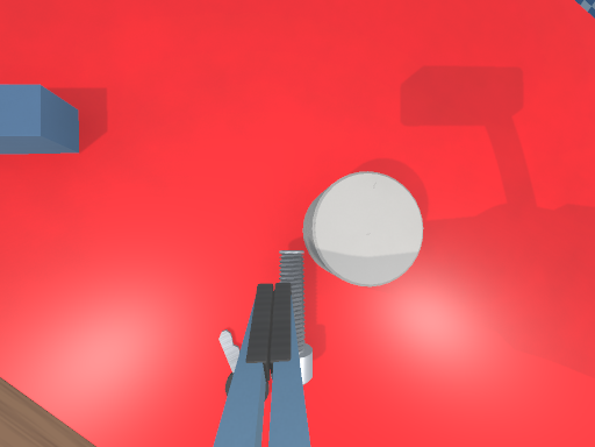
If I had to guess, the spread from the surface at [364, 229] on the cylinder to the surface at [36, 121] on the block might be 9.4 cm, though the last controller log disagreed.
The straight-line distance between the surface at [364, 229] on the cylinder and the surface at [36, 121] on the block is 17.6 cm.
